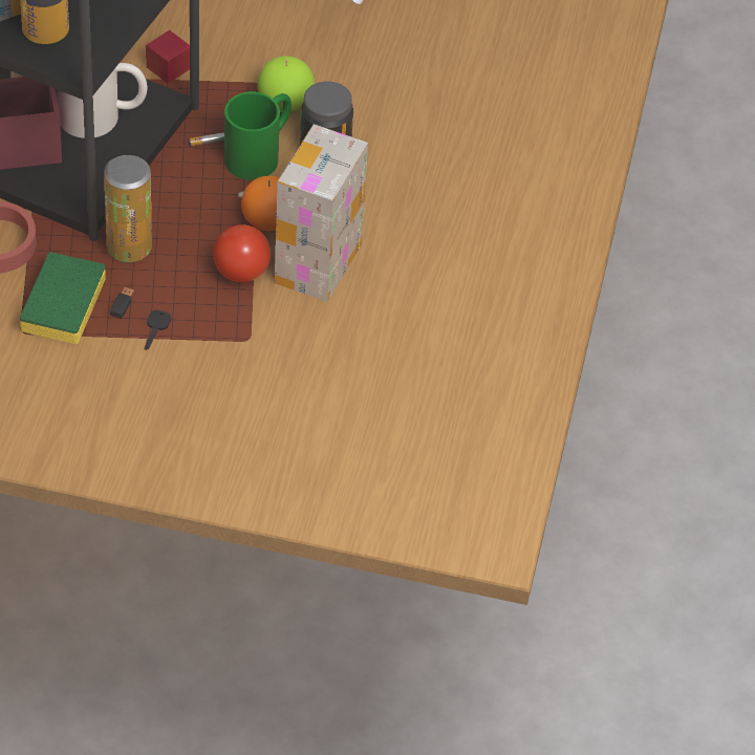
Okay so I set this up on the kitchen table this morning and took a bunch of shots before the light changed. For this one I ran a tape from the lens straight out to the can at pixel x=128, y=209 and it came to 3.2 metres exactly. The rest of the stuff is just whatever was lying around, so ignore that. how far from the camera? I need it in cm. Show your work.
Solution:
Distance from the camera ≈ 320.0 cm (from the question)
Answer: 320.0 cm
